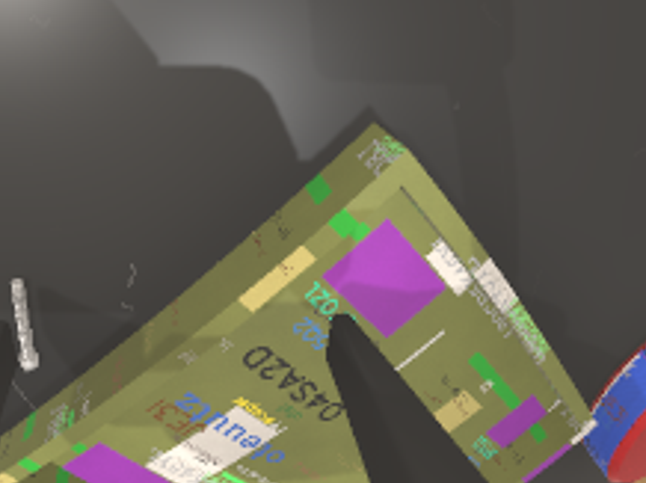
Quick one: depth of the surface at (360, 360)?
Roughly 13.2 cm.
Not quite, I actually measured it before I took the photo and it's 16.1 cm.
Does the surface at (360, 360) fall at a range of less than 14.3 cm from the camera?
no
